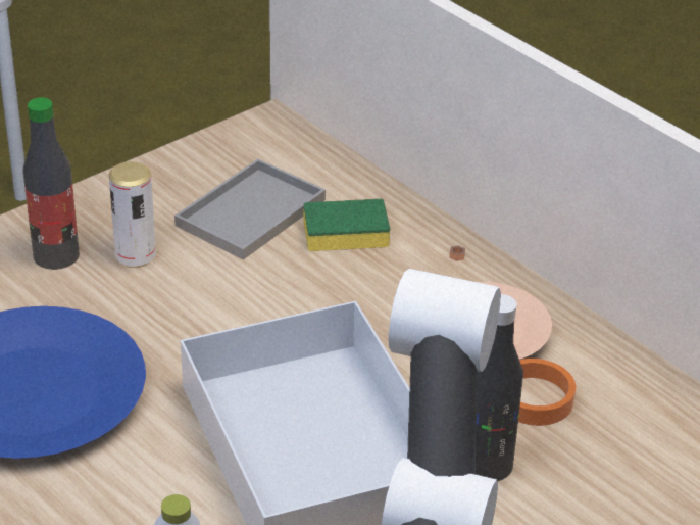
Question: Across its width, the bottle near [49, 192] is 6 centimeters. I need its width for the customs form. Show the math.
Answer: True size ≈ 6.0 cm (your figure)
There's nothing to calculate: the width is 6.0 cm.
